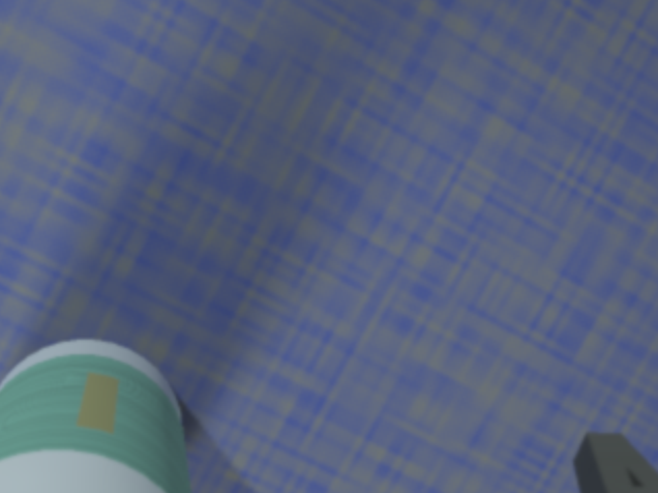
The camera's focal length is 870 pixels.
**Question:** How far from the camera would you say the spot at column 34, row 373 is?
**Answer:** Roughly 19.8 centimeters

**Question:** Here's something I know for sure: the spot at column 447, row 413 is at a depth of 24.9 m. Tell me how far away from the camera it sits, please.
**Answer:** It looks closer to 24.9 centimeters, so I'd double-check that 24.9 m.

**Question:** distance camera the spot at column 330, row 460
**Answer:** Roughly 24.3 centimeters

